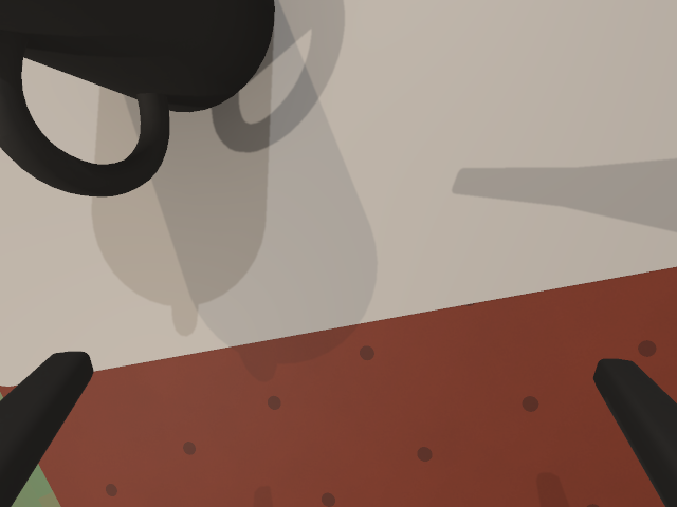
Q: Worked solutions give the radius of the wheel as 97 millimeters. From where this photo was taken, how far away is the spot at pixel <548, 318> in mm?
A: 182 millimeters
